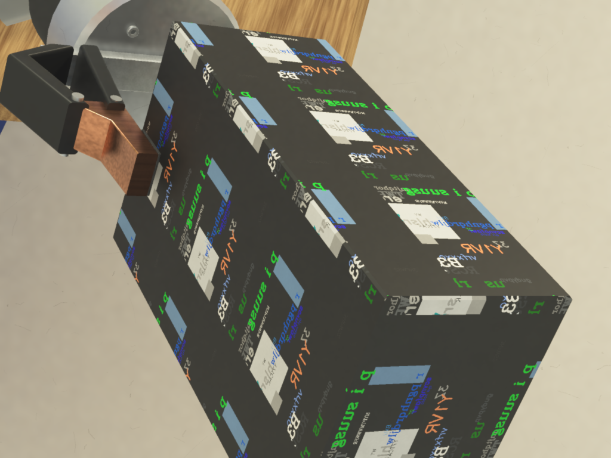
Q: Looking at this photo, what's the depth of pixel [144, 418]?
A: Roughly 148.5 centimeters
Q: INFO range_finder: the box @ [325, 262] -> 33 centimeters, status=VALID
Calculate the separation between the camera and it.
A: 33 centimeters
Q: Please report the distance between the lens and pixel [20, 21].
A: Roughly 60.4 centimeters
